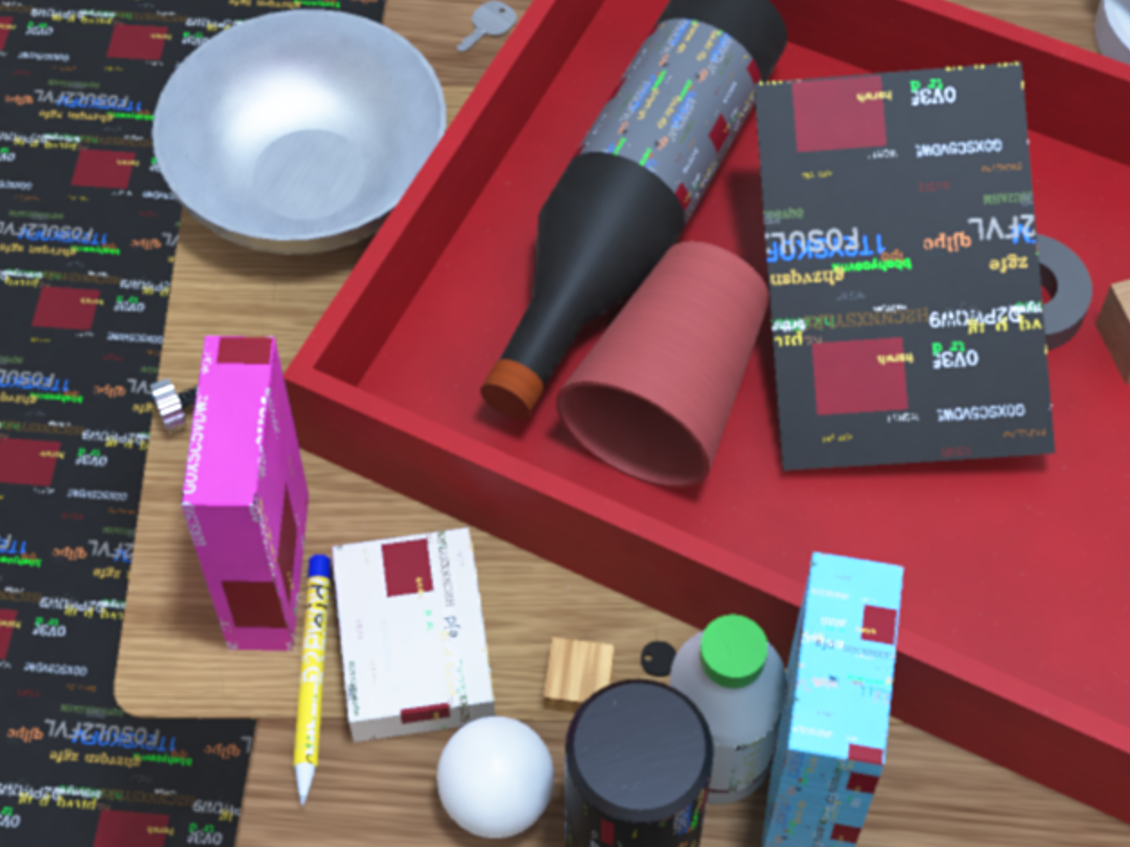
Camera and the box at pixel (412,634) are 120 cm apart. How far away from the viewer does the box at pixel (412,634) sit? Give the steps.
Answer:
Distance from the camera = 120.0 cm (from the question)
So the depth is 120.0 cm.
